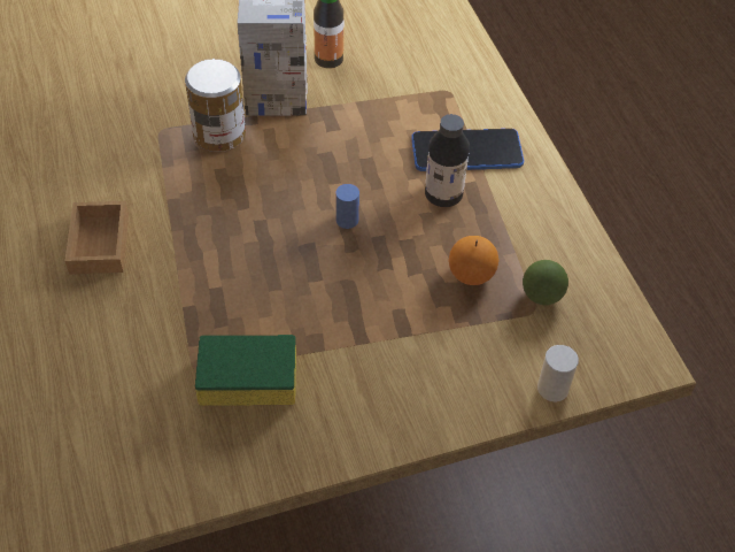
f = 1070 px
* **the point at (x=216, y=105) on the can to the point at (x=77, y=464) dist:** 0.5 metres
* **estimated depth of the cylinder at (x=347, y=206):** 1.4 metres
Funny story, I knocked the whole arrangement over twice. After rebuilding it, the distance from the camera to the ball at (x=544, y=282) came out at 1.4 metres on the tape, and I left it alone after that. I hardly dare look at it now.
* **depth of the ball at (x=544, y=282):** 1.4 metres
